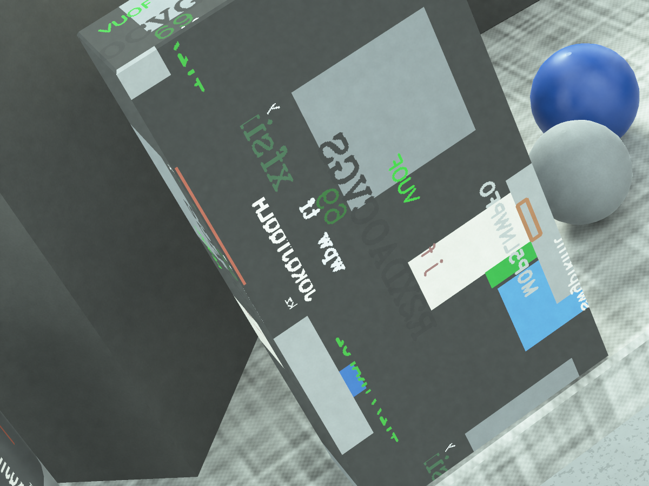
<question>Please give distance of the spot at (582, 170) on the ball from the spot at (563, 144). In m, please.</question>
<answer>approximately 0.012 meters</answer>
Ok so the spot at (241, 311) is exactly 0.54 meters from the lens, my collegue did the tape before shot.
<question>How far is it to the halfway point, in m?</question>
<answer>0.27 meters</answer>
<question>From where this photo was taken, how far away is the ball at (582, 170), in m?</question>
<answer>approximately 0.492 meters</answer>
